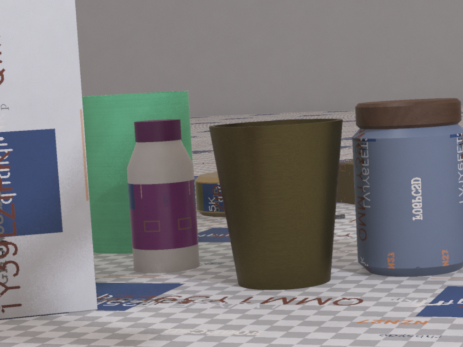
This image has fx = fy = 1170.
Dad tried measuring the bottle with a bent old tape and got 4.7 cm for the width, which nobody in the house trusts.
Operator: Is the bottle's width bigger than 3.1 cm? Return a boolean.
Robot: true
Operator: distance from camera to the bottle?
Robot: The distance between the lens and the bottle is 73.9 cm.
